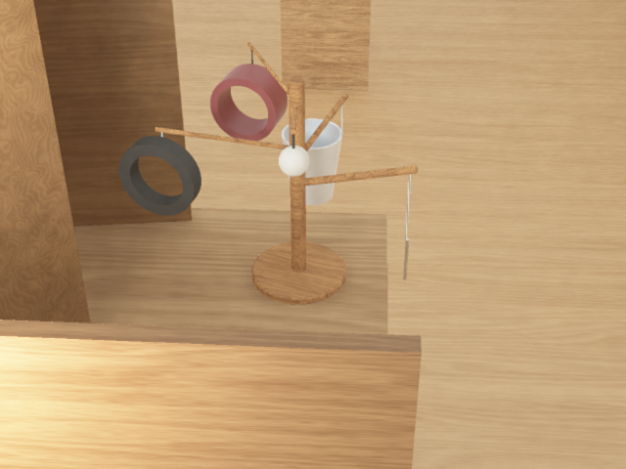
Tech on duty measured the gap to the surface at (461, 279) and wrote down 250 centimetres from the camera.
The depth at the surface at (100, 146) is 140.5 centimetres.
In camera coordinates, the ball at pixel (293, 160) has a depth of 116.7 centimetres.
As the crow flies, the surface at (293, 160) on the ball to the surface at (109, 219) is 42.9 centimetres.
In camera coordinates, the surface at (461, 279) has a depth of 250 centimetres.
